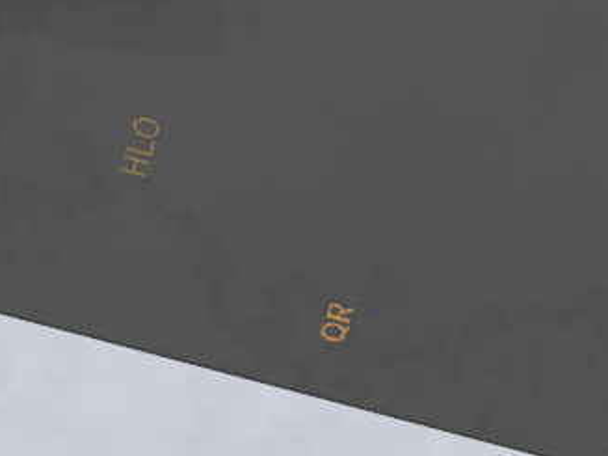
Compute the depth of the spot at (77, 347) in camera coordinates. around 1.087 m
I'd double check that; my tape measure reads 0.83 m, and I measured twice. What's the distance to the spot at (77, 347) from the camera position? 0.83 m
